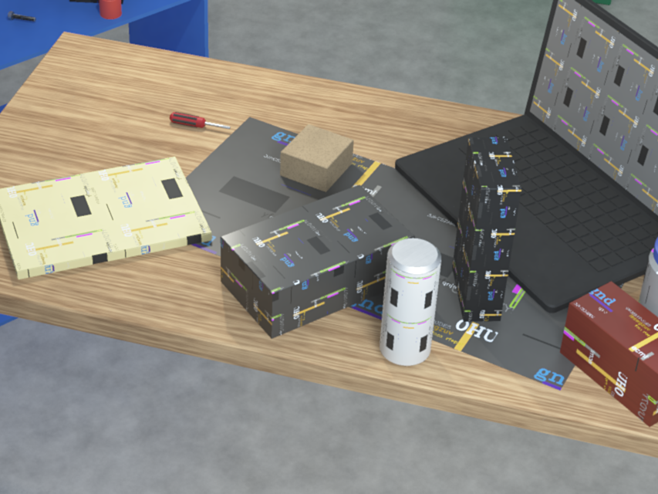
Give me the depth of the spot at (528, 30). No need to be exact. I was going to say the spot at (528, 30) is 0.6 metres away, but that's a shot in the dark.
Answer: 3.7 metres
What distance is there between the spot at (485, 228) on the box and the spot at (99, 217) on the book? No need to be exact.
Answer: 0.5 metres
